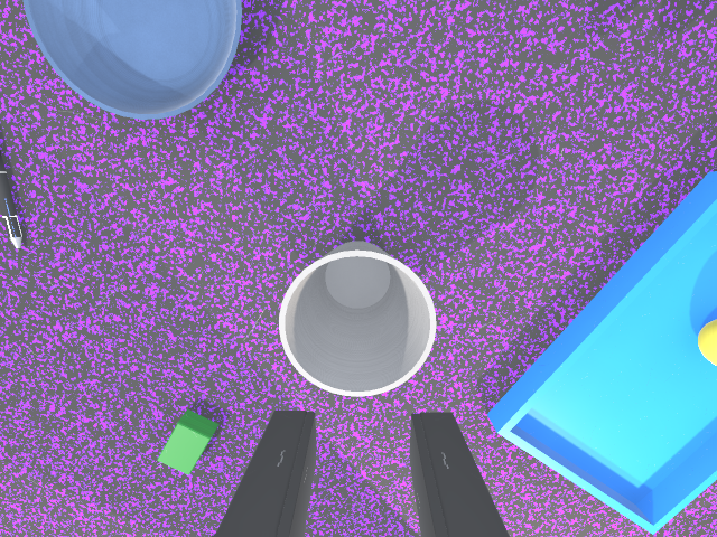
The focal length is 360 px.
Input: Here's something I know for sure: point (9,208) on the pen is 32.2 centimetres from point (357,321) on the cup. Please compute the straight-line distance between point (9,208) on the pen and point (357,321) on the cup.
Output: It comes to 32.2 centimetres.
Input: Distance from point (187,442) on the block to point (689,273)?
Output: I get 50.8 centimetres.
